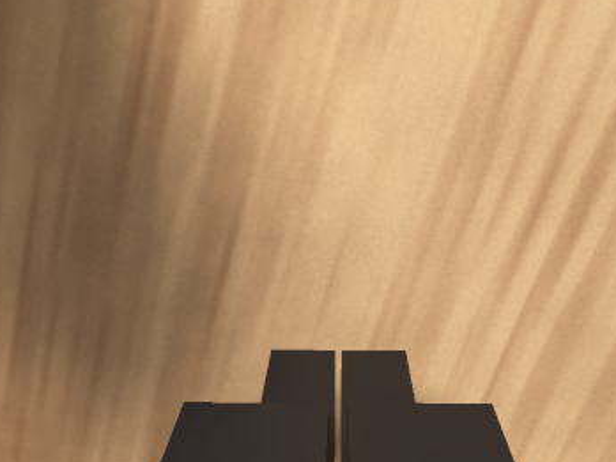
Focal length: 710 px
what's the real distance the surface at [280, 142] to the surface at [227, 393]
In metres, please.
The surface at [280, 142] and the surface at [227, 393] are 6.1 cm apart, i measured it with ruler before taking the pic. No need to estimate: it's 0.061m.
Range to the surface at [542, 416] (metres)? The camera is 0.159m from the surface at [542, 416].
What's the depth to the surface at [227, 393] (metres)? The camera is 0.163m from the surface at [227, 393].
